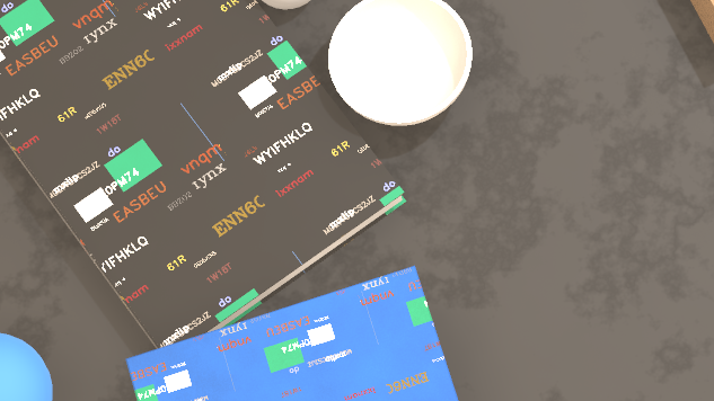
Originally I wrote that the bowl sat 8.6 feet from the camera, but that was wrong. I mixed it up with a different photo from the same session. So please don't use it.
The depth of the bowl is 6.3 feet.
